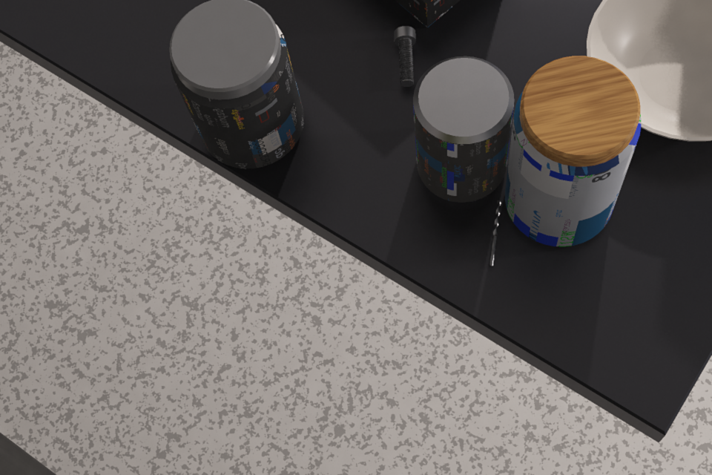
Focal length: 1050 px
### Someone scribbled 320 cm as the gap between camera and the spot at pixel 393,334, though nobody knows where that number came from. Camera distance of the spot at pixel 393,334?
159.1 cm

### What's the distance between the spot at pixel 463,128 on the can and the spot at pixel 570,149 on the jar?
9.2 cm

